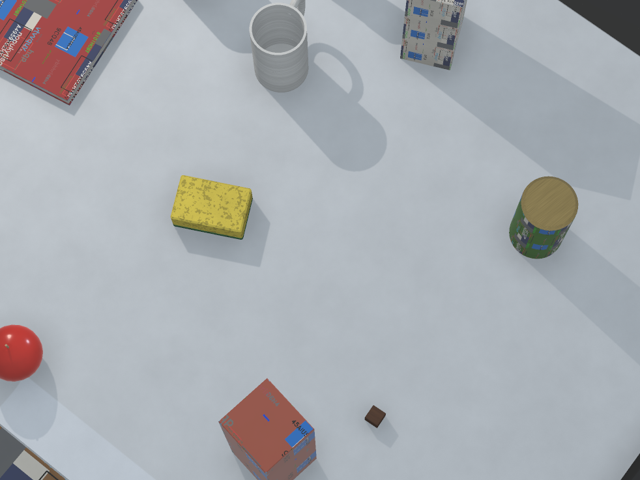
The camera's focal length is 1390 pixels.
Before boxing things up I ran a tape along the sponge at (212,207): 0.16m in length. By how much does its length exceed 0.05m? 0.11m
